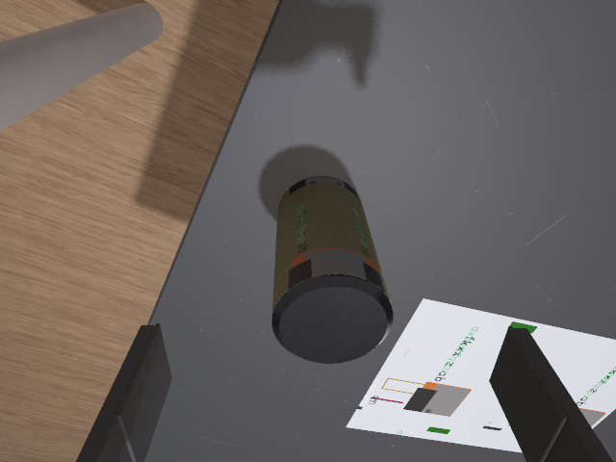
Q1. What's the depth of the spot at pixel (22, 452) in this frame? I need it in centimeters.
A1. 213.7

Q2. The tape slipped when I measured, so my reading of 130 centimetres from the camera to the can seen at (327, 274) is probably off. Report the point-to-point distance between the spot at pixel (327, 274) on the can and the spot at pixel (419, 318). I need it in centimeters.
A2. 21.5

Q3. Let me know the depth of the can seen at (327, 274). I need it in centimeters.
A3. 20.7

